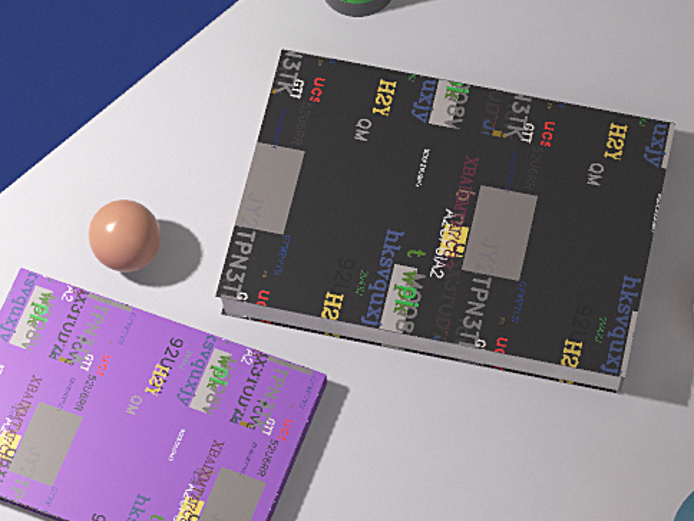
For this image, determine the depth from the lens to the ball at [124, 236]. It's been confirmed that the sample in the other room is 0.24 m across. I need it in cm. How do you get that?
Physical size ≈ 3.9 cm
Edge pixels: (88, 236), (159, 236)
Size in pixels = 159 - 88 = 71 px
Focal length ≈ 1850 px
Distance = focal length · physical size / size in pixels = 1850 · 3.9 / 71 = 101.6 cm
